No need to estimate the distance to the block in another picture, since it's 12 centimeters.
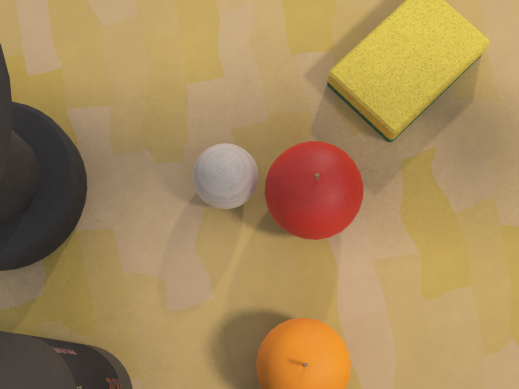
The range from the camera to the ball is 50.3 centimeters.
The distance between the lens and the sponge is 54.5 centimeters.
